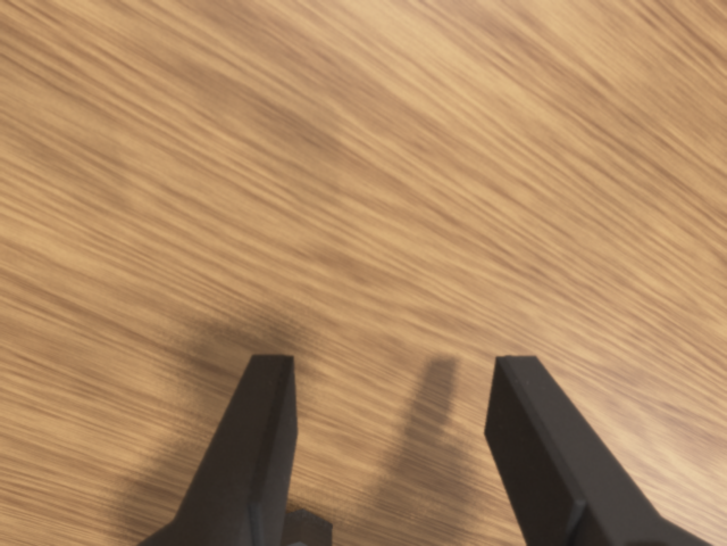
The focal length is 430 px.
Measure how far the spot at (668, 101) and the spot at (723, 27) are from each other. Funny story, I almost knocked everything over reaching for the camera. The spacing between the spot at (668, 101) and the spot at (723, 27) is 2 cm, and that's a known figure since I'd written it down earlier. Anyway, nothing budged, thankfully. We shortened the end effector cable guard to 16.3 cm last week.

2 cm

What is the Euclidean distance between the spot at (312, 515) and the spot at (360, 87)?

approximately 15.8 cm

